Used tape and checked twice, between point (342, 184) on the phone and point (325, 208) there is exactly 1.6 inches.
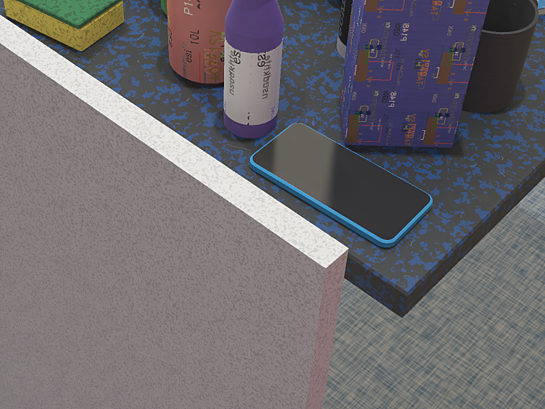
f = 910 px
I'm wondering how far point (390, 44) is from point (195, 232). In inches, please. 12.8 inches
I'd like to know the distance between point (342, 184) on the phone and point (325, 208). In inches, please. 1.6 inches
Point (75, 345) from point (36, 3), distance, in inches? 16.9 inches
